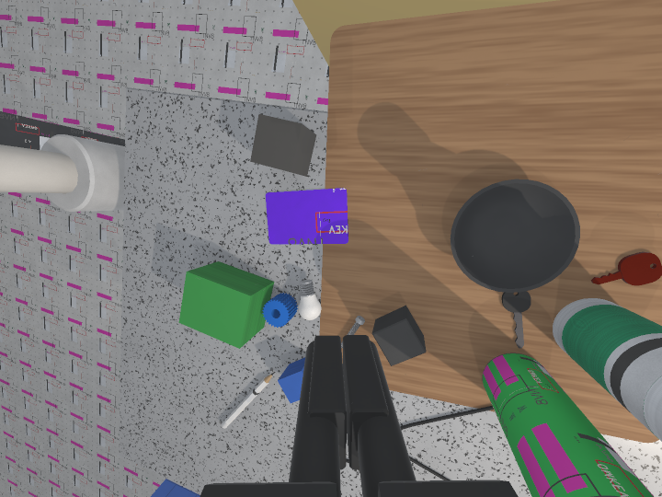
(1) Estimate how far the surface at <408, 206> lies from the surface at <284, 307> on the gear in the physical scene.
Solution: About 15 cm.
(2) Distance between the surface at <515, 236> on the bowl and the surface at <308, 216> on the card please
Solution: About 18 cm.
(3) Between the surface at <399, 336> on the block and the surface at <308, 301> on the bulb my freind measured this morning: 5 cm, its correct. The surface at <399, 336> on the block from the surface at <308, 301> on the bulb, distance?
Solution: 5 cm.
